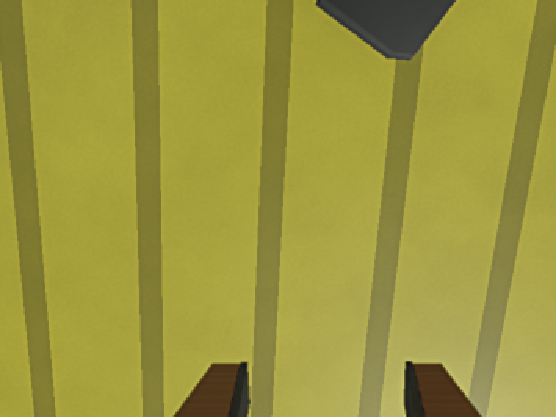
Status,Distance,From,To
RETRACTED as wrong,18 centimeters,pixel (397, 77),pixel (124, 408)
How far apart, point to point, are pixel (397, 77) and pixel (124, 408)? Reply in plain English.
16.1 centimeters or so.
